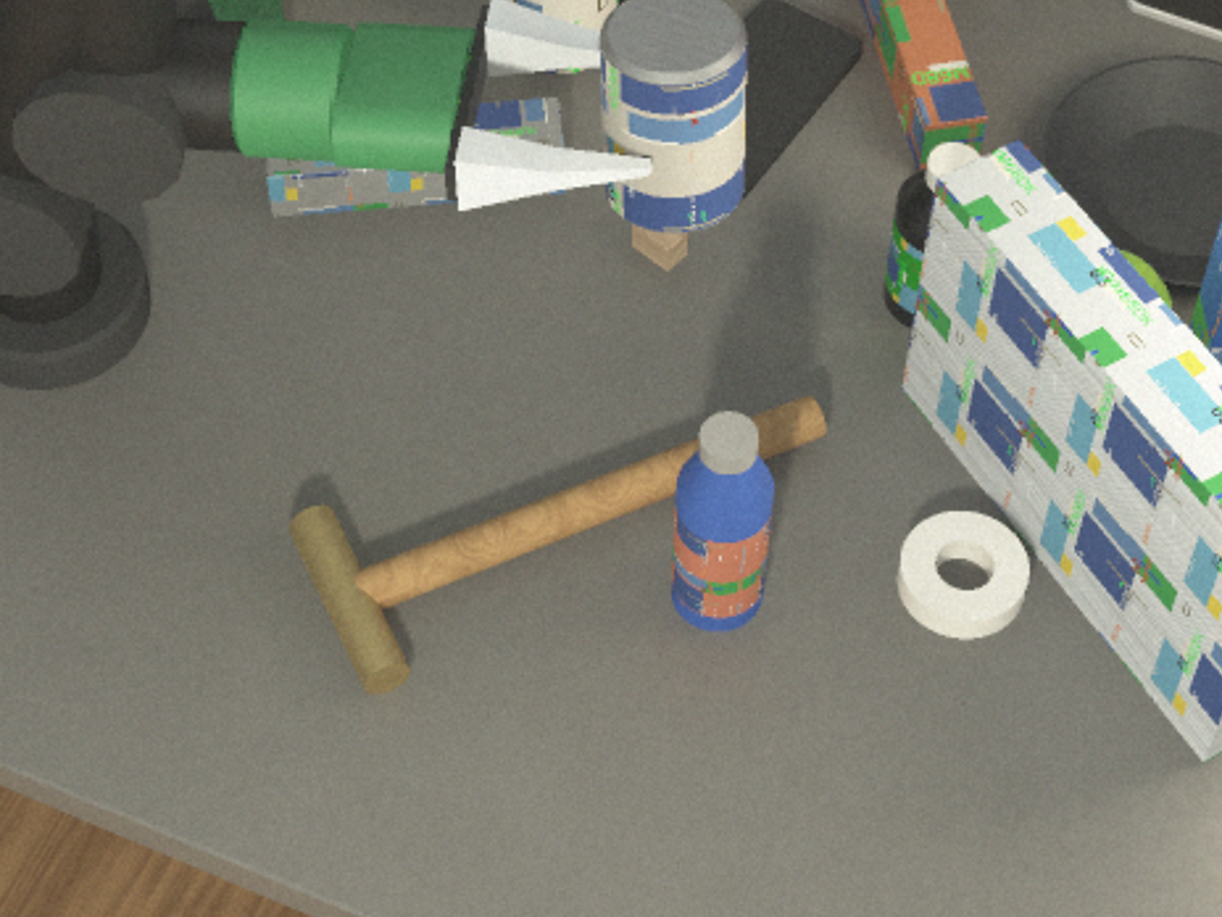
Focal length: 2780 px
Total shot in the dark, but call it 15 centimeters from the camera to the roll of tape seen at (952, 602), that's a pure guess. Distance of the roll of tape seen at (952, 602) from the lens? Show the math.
Physical size ≈ 7.0 cm
Endpoints: (899, 574), (1028, 574)
Size in pixels = 1028 - 899 = 129 px
Depth = focal length · physical size / size in pixels = 2780 · 7.0 / 129 = 150.9 cm
